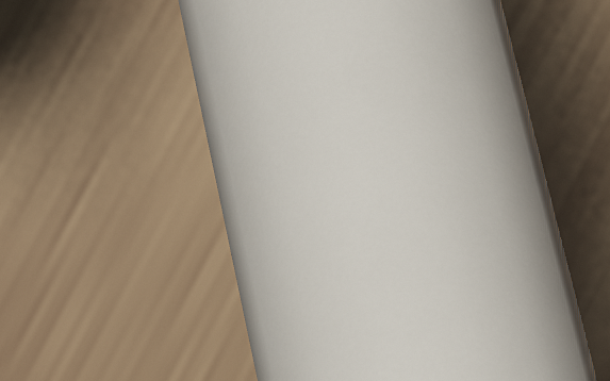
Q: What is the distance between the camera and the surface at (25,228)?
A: 806 millimeters
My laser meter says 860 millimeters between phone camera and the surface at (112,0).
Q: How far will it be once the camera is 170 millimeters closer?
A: 690 millimeters
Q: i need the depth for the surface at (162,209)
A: 855 millimeters
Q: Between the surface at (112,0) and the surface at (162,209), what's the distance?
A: 39 millimeters
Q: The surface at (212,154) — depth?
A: 679 millimeters
